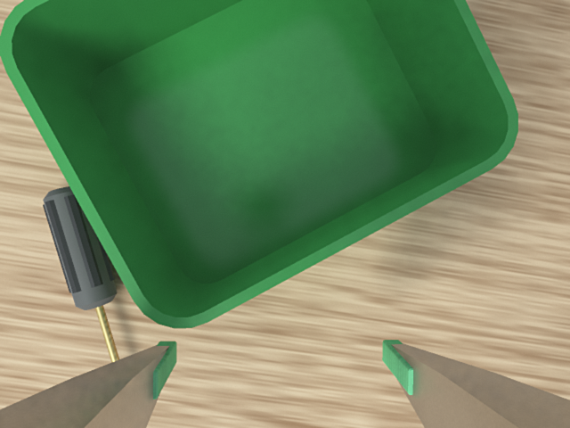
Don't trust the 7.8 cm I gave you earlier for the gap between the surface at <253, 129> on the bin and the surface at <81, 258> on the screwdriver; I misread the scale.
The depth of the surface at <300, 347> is 20.2 cm.
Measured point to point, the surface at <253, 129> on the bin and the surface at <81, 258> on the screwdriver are 10.5 cm apart.
